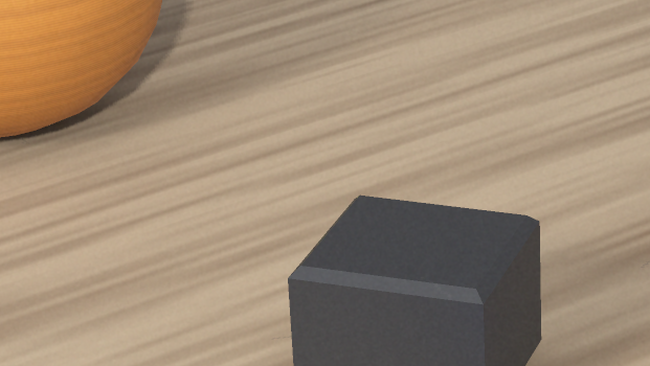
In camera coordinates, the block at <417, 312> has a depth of 12.9 inches.
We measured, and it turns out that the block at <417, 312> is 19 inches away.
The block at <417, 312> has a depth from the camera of 19 inches.
